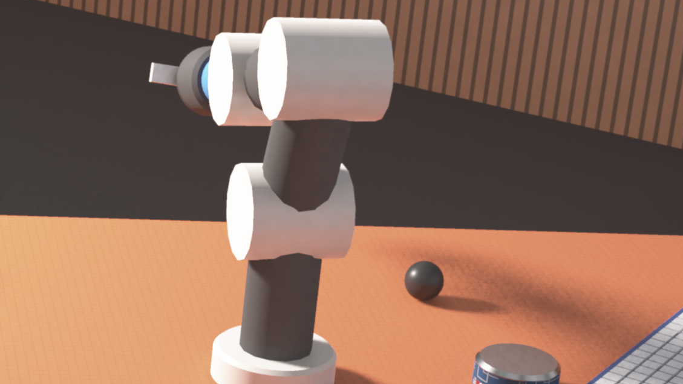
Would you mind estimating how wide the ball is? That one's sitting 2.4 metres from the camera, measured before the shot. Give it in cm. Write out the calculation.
Distance = 240.0 cm (as stated)
Edges: (404, 280), (443, 280)
Span in the image = 443 − 404 = 39 px
Focal length ≈ 2260 px
Real span = distance × span in the image ÷ focal length = 240.0 × 39 ÷ 2260 = 4.1 cm
